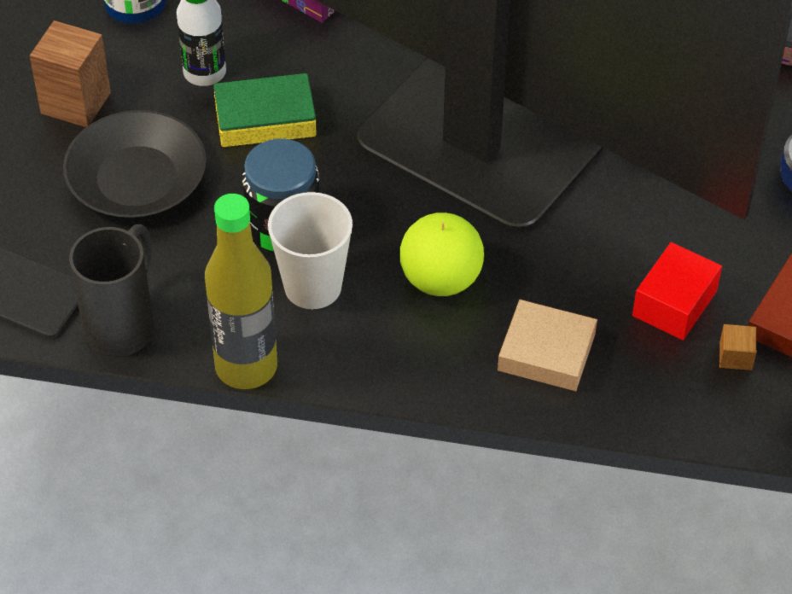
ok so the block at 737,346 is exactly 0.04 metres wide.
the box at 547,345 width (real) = 0.09 metres
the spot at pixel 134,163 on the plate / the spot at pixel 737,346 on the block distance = 0.77 metres
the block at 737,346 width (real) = 0.04 metres
